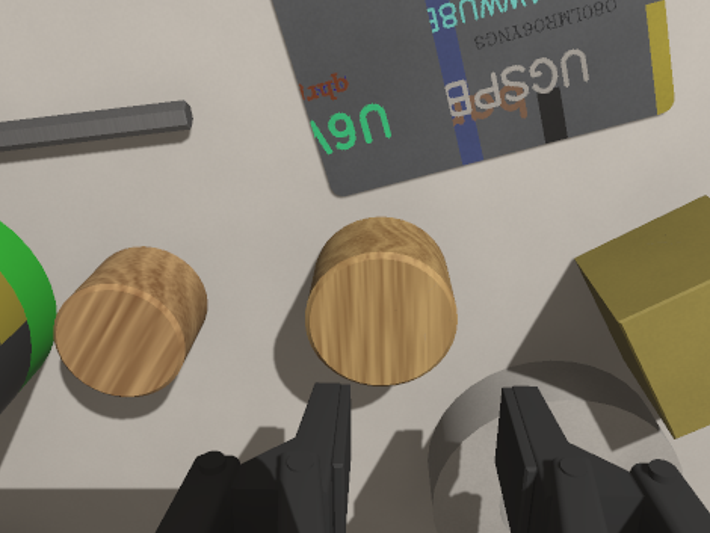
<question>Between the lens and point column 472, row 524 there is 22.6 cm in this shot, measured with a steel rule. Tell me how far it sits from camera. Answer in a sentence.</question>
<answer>The camera is separated from point column 472, row 524 by 22.6 cm.</answer>
